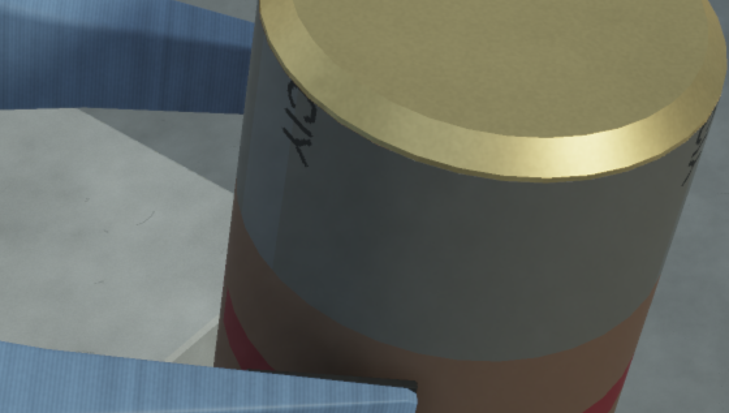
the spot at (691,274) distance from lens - 1989 millimeters
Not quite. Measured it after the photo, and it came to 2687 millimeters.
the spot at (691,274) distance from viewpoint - 2687 millimeters
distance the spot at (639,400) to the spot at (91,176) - 1412 millimeters
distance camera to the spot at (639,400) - 2536 millimeters
